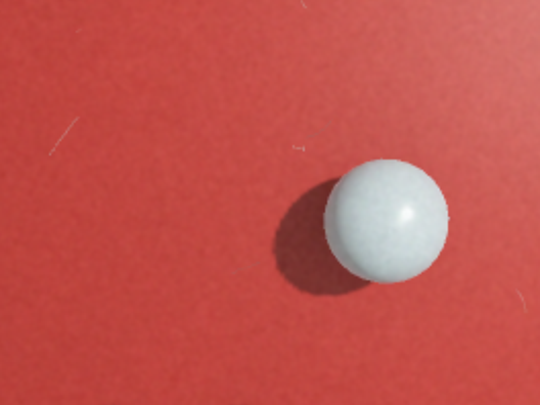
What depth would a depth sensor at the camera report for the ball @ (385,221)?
~171 mm.
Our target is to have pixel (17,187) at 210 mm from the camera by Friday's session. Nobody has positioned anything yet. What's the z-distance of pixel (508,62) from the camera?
~200 mm.
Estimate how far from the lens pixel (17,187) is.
~228 mm.
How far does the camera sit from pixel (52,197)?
~227 mm.
